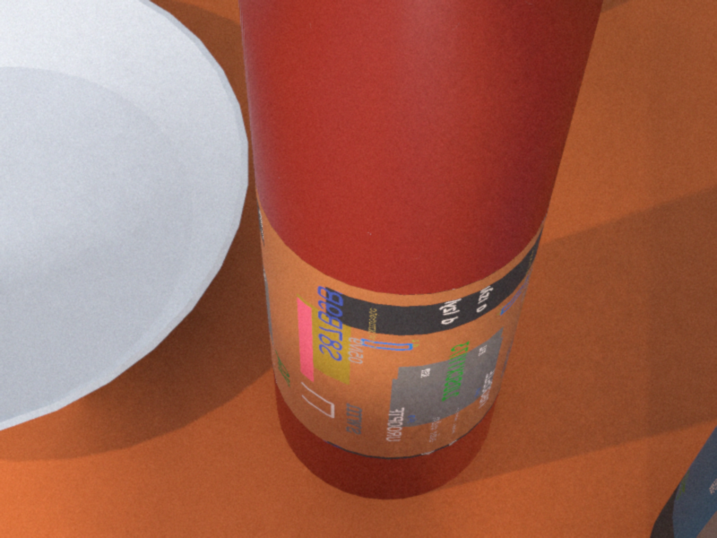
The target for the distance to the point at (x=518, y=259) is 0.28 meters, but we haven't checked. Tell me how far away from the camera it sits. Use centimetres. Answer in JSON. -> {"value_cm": 33.7}
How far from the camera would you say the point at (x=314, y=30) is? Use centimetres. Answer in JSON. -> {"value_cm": 25.9}
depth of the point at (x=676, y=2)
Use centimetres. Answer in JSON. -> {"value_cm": 60.2}
